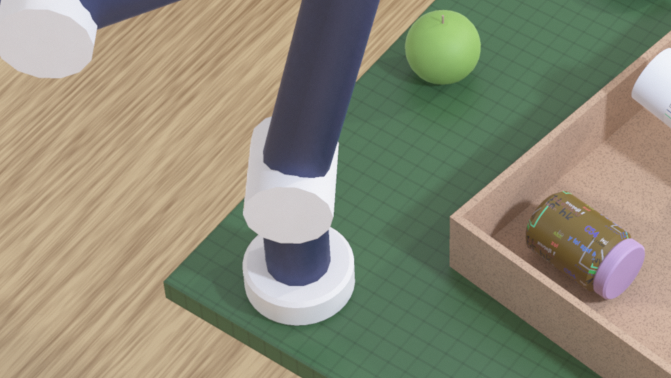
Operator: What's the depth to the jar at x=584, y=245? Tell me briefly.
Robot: That's 6.7 feet.
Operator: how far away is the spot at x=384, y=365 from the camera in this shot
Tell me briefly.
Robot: Looks like 6.7 feet.
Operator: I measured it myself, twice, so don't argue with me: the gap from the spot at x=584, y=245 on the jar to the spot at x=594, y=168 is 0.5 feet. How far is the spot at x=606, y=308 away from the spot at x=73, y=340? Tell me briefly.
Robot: Straight line: 3.3 feet.
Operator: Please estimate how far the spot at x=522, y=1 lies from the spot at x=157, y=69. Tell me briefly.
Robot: It comes to 3.2 feet.
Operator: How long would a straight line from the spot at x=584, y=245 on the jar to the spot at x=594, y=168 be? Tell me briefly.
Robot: Straight line: 0.5 feet.
